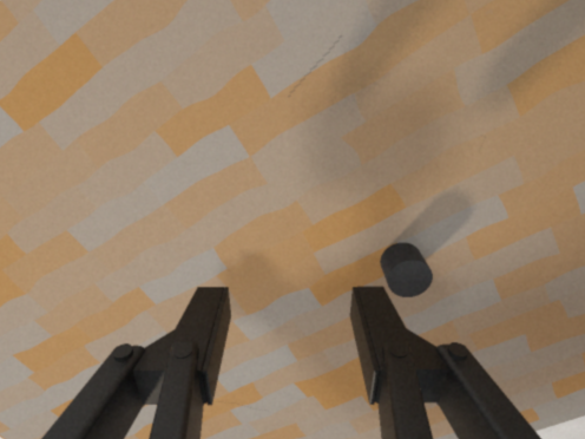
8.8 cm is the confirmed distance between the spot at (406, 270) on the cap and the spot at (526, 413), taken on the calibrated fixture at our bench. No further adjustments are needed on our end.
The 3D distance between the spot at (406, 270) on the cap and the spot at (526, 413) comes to 8.8 cm.
